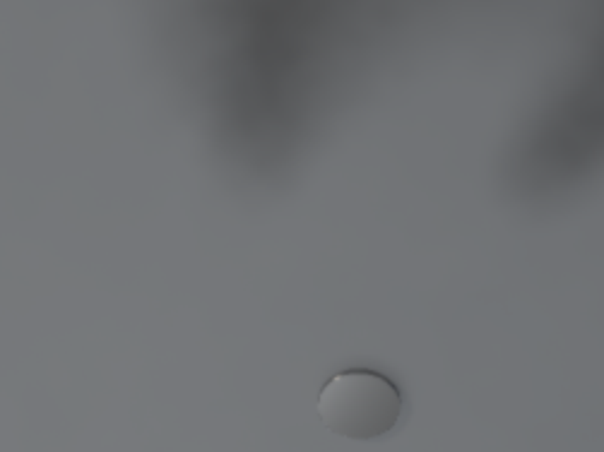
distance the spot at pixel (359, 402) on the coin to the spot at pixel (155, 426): 57 millimeters
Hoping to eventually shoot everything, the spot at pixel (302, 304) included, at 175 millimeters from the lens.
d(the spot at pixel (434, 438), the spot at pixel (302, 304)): 54 millimeters
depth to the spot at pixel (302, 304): 177 millimeters
